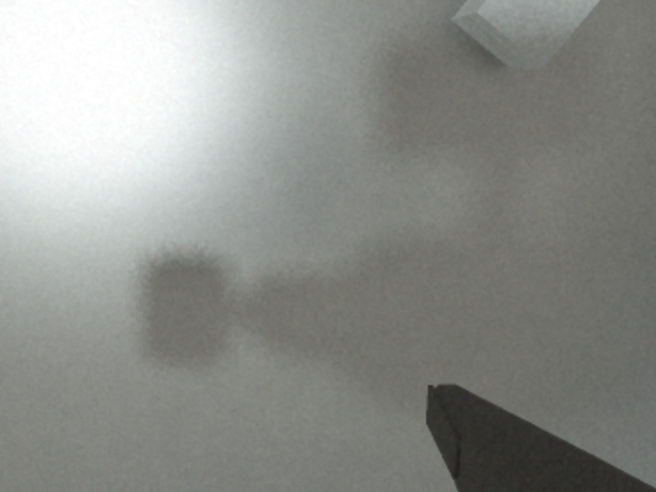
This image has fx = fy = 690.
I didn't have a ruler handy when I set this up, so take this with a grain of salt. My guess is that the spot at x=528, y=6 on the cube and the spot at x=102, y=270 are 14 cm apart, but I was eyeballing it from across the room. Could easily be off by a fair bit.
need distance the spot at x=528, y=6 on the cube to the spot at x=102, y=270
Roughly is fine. Looks like 16 cm.
